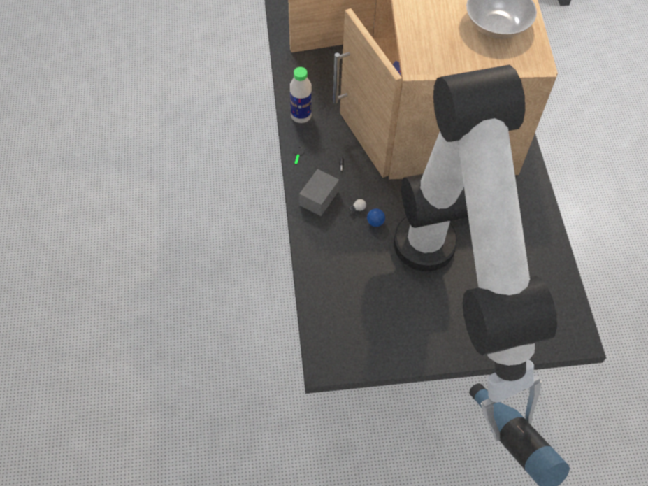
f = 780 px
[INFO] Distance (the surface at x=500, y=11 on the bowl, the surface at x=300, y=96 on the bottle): 0.48 metres.
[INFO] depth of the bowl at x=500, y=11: 1.61 metres.
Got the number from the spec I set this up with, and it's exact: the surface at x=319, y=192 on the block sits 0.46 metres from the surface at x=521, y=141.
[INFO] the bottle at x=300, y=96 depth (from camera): 1.82 metres.
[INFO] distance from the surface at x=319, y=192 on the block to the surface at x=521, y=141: 0.46 metres.
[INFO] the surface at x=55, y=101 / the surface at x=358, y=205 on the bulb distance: 1.54 metres.
